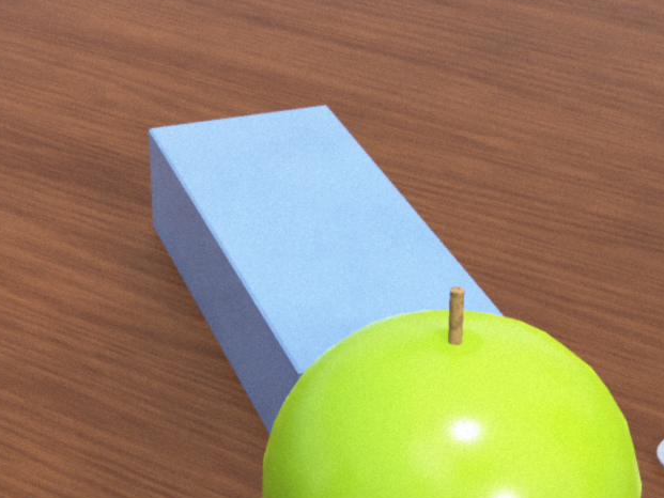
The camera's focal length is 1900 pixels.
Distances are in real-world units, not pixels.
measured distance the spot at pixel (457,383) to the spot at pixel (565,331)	14.1 cm
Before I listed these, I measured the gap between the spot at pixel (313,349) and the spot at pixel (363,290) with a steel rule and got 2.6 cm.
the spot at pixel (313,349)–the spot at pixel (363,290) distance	2.6 cm
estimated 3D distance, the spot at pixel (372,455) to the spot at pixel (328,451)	0.8 cm
